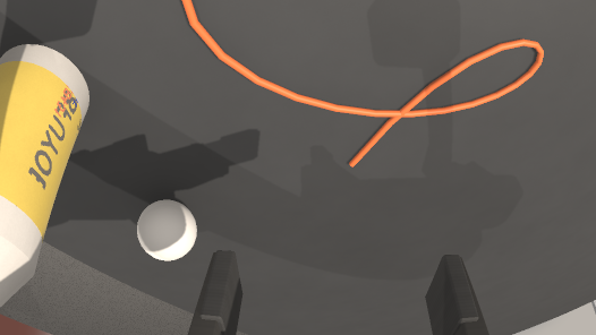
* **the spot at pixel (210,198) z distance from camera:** 25.9 cm
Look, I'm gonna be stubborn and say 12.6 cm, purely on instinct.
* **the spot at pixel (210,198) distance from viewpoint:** 25.9 cm
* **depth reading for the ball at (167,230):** 22.7 cm
